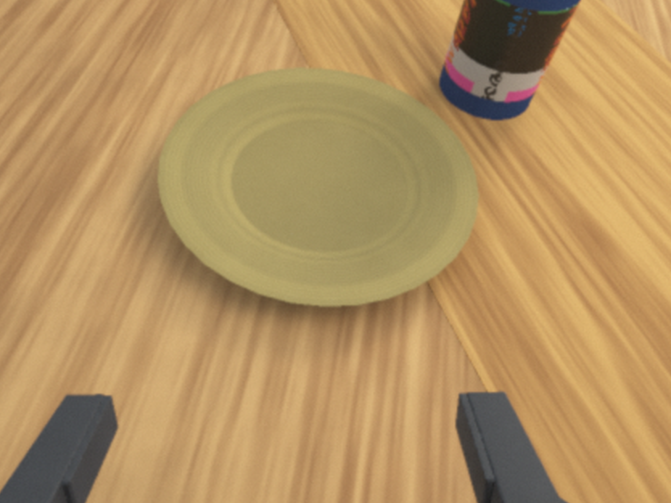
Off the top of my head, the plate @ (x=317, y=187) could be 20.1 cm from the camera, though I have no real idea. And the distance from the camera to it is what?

30.5 cm or so.

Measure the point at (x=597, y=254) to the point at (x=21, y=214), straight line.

I'd say 29.3 cm.

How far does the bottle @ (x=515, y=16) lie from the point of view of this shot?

Depth: 30.3 cm.

